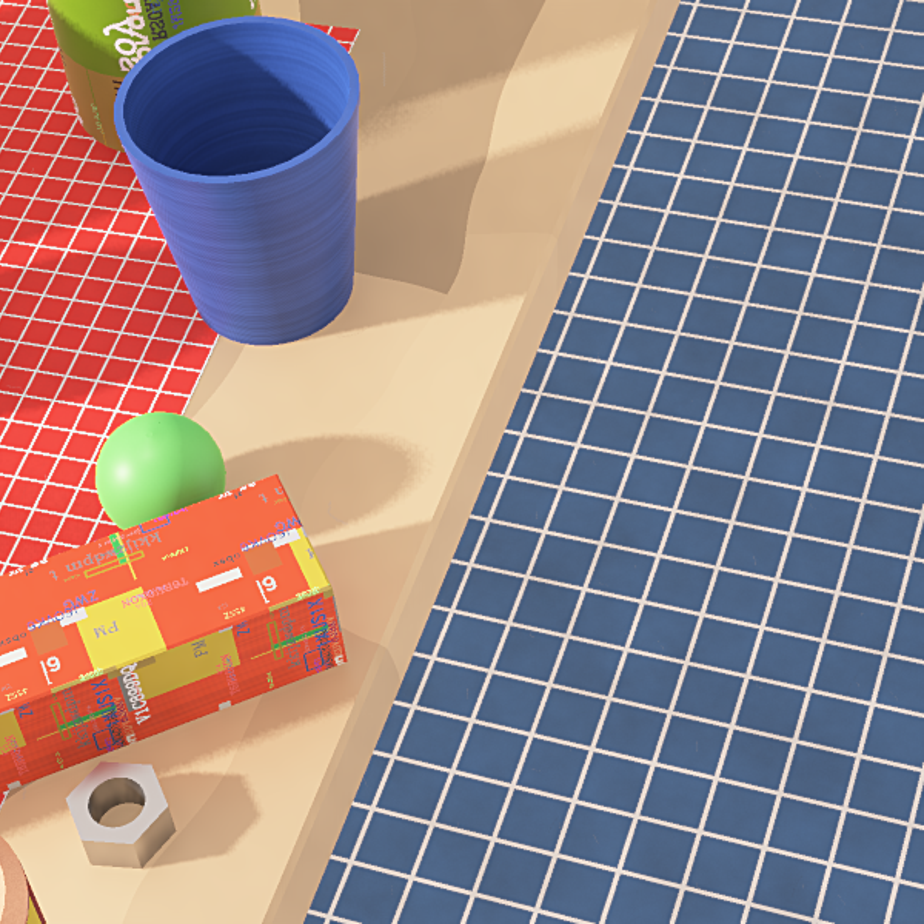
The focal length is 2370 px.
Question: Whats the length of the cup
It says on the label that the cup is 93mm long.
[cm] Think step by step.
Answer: True size = 9.3 cm (from the question)
There's nothing to calculate: the length is 9.3 cm.
